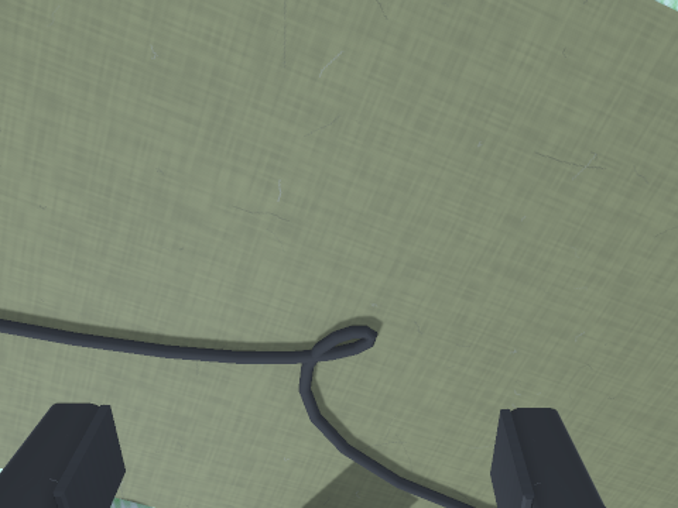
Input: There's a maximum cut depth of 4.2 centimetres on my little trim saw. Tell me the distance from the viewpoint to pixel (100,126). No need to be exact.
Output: Its depth is about 21 centimetres.
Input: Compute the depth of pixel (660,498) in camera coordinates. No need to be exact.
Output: About 28 centimetres from the camera.
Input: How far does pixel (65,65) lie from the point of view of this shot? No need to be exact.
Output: 21 centimetres, roughly.
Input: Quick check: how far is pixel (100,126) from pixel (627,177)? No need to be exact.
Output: Roughly 18 centimetres in a straight line.
